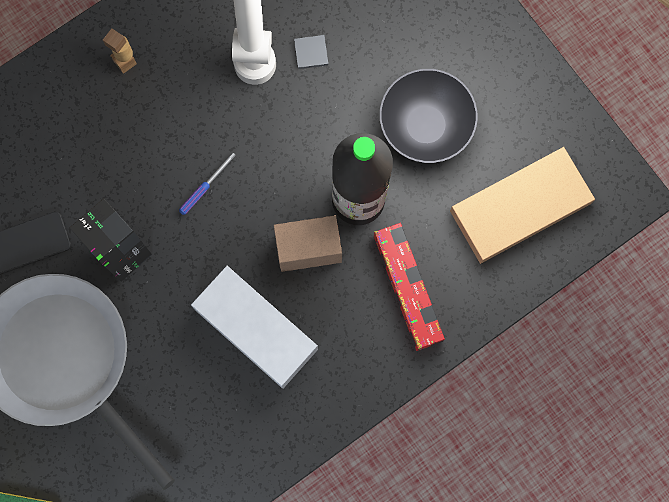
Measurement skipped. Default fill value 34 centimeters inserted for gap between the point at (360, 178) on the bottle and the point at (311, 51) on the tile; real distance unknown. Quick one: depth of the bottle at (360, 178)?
About 166 centimeters from the camera.

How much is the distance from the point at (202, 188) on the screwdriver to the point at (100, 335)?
They're about 29 centimeters apart.

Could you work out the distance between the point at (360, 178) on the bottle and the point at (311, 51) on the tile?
approx 38 centimeters

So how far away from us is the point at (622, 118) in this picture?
268 centimeters, roughly.

